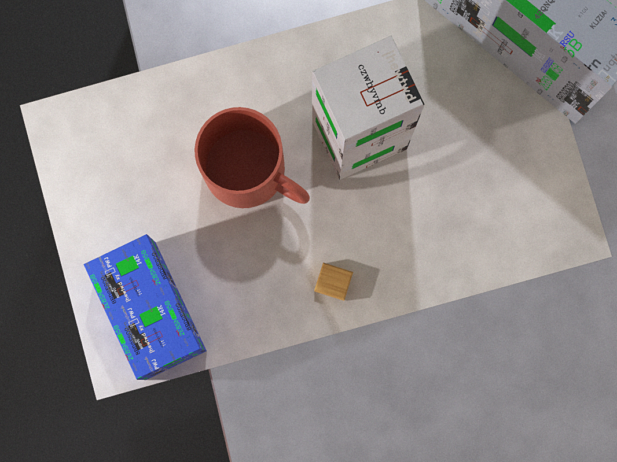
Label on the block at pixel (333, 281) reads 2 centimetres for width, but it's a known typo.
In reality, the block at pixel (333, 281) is 3 centimetres wide.
